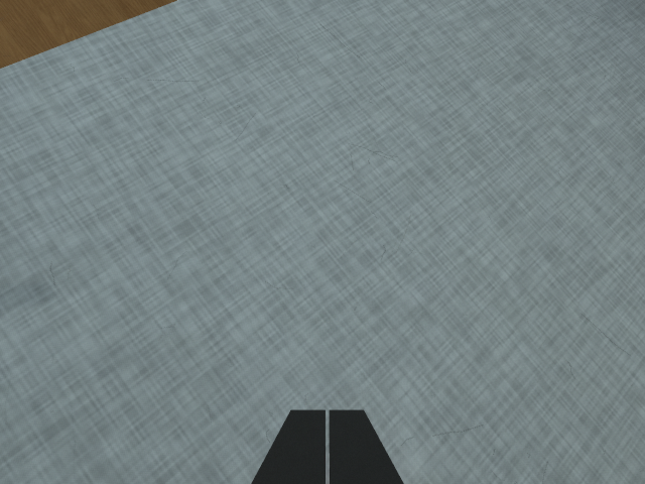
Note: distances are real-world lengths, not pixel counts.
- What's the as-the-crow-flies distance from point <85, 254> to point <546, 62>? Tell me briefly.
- Looks like 43.1 centimeters.
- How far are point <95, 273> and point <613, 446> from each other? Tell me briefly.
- Around 35.9 centimeters.
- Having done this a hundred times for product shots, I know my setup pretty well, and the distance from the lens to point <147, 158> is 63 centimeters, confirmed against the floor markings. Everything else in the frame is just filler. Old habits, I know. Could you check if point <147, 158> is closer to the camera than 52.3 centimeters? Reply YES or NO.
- NO
